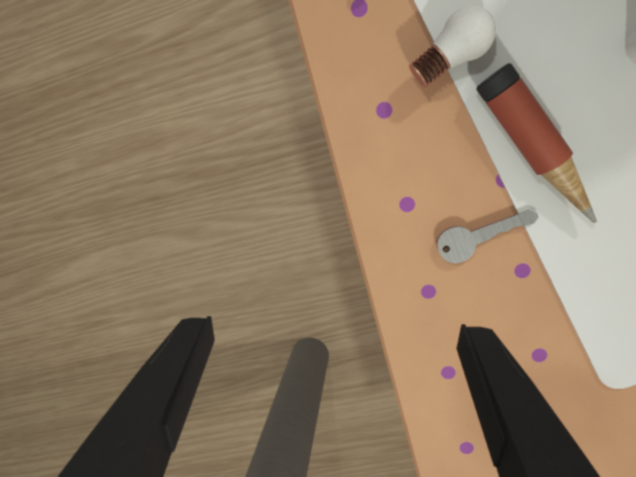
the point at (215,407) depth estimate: 111 cm
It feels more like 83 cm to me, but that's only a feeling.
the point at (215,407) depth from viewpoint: 111 cm
